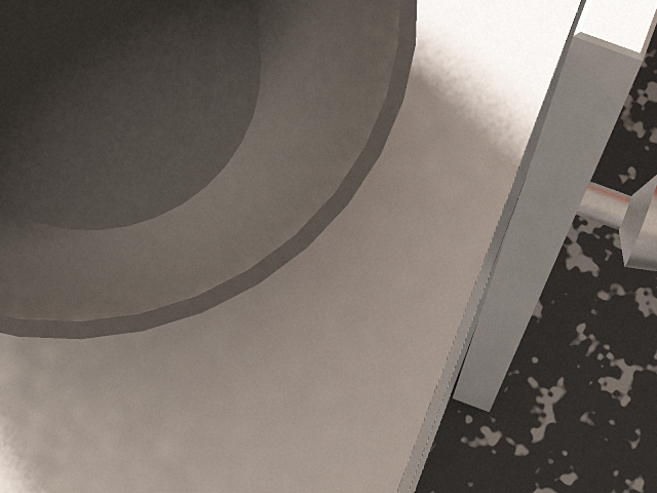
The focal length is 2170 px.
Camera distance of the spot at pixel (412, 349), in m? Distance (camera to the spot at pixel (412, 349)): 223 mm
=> Along the camera's viewing axis, the spot at pixel (412, 349) is 0.223 m out.
